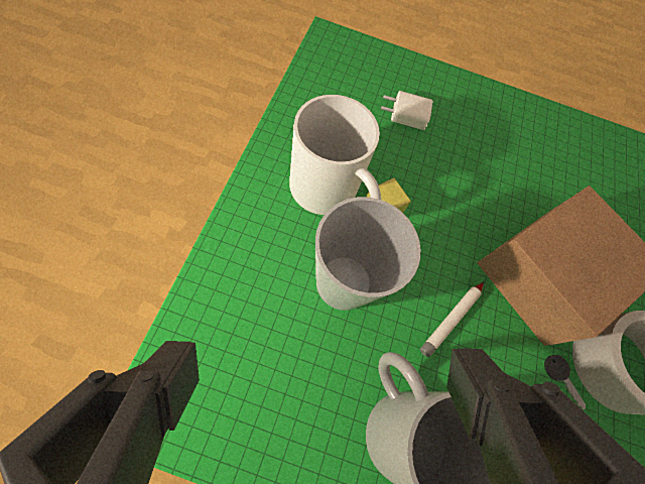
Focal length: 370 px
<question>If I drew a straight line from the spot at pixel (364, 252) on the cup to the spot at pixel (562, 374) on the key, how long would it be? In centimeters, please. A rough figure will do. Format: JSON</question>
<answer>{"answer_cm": 24}</answer>
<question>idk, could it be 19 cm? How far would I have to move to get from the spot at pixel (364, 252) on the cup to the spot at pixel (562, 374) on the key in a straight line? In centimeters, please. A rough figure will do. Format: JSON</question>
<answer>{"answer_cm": 24}</answer>
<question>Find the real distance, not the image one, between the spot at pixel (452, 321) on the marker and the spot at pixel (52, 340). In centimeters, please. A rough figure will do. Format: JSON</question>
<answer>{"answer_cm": 131}</answer>
